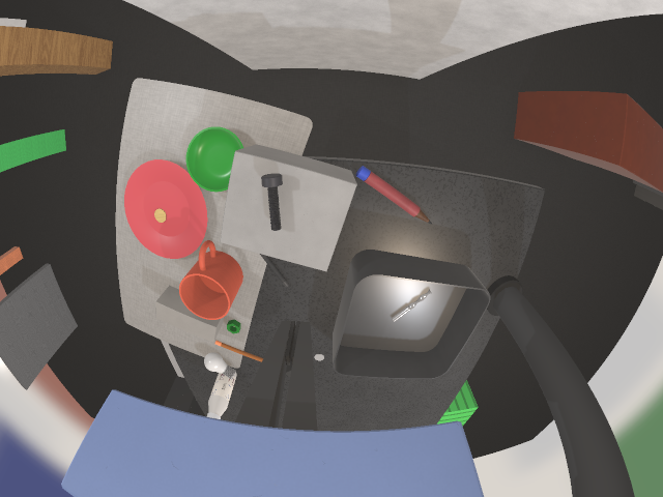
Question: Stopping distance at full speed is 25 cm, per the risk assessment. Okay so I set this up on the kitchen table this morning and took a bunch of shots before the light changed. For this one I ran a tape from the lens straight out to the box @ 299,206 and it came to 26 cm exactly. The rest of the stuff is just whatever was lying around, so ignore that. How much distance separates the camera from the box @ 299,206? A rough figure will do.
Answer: 26 cm

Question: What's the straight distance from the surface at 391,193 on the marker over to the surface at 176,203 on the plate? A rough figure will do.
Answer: ~29 cm

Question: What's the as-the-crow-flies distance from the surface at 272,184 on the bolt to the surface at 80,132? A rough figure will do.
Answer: ~162 cm

